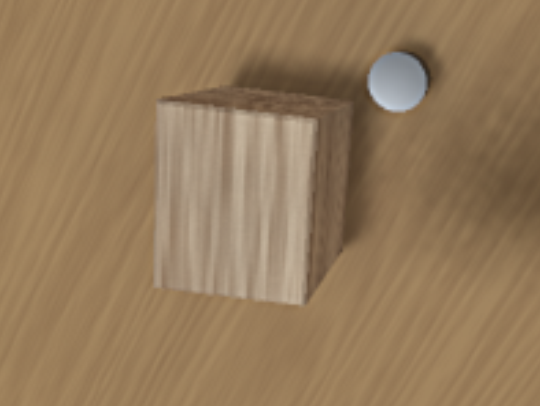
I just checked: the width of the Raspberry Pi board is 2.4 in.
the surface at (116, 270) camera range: 11.3 in.
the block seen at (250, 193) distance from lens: 8.1 in.
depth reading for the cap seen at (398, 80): 8.7 in.
